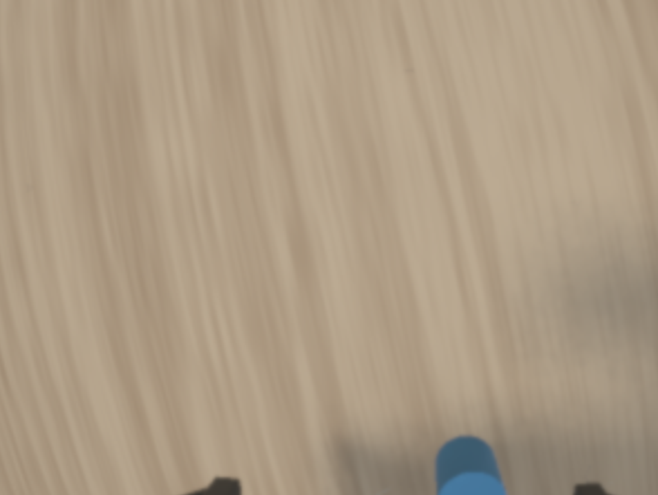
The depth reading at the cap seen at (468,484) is 148 millimeters.
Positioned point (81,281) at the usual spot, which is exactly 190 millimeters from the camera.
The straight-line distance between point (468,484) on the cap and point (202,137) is 124 millimeters.
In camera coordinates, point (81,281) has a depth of 190 millimeters.
